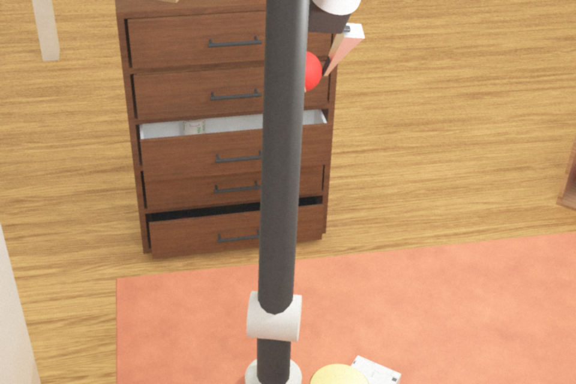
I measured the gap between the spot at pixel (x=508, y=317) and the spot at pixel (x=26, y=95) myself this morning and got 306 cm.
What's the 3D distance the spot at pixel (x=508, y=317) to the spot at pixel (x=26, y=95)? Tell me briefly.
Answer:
Straight line: 306 cm.
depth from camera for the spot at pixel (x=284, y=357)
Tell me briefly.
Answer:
That's 135 cm.
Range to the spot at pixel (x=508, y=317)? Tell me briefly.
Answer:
The depth is 161 cm.
